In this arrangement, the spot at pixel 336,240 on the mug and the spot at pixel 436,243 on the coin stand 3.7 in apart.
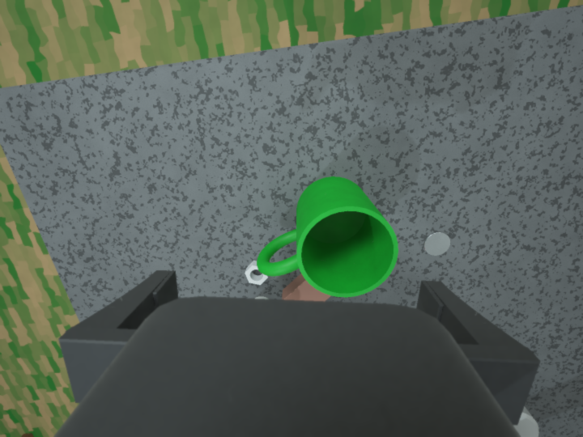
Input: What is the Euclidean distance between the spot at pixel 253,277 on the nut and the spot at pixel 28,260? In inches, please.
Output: approximately 61.9 in
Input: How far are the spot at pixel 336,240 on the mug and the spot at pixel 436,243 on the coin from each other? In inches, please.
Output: 3.7 in
